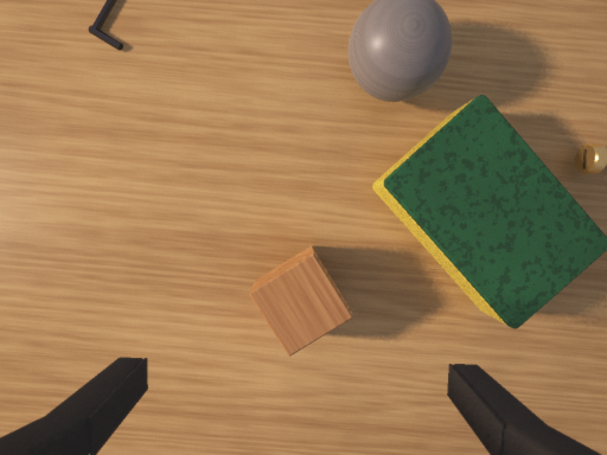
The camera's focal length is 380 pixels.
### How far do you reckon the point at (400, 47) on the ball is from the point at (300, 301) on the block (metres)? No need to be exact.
0.14

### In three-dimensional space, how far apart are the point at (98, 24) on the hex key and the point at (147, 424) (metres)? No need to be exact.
0.26

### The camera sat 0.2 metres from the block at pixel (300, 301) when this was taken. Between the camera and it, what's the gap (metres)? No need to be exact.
0.2

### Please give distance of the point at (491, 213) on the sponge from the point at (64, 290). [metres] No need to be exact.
0.26

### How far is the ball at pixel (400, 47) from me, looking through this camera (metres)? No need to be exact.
0.18

